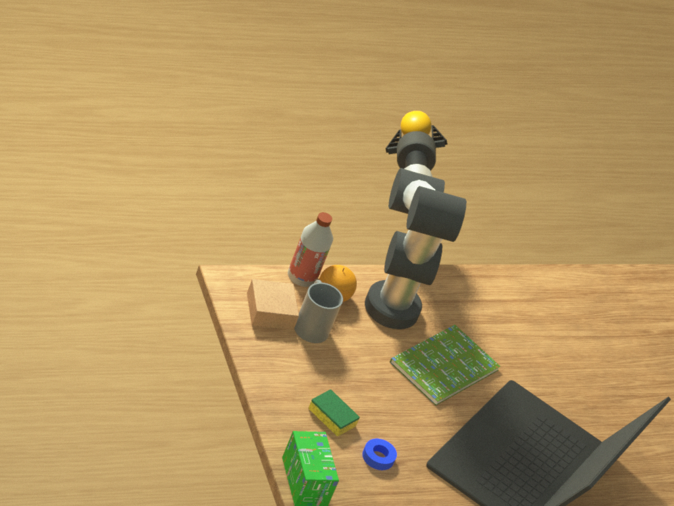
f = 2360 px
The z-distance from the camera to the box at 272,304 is 4.7 meters.
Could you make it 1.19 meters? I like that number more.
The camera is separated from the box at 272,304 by 4.7 meters.
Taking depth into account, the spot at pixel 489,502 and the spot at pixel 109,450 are 1.03 meters apart.
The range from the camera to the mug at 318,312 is 4.66 meters.
